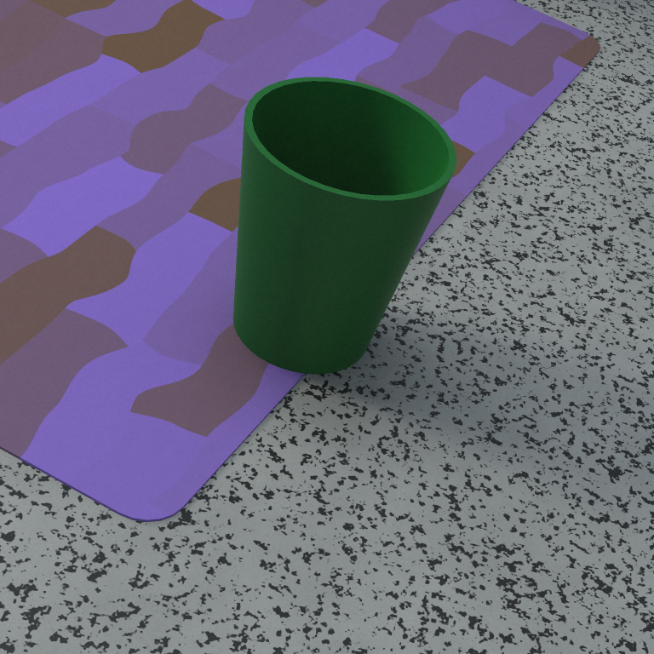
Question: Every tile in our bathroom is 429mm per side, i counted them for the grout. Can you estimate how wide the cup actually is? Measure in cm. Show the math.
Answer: Depth ≈ 54.4 cm
Edge pixels: (239, 221), (424, 231)
Size in the image = sqrt((424 - 239)^2 + (231 - 221)^2) = 185 px
Focal length ≈ 1440 px
Actual size = depth * size in the image / focal length = 54.4 * 185 / 1440 = 7.0 cm
